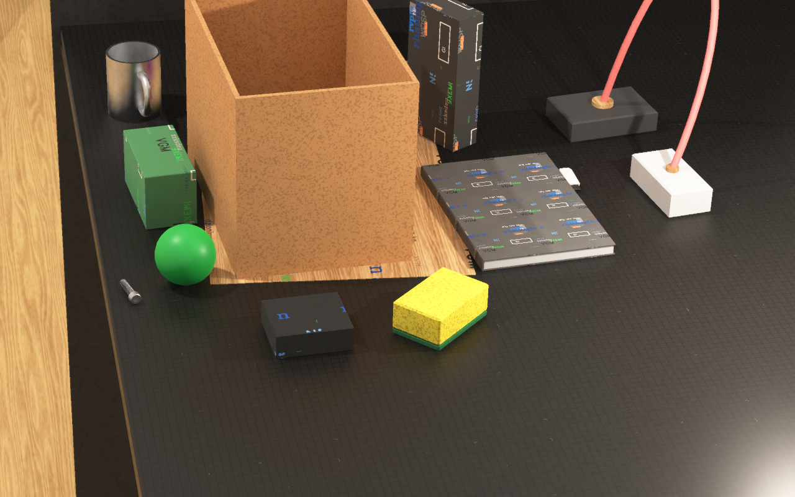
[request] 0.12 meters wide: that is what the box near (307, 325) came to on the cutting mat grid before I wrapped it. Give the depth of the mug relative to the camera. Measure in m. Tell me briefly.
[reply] 3.51 meters.
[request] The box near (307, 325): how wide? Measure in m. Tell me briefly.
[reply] The stated value is 0.12 meters.
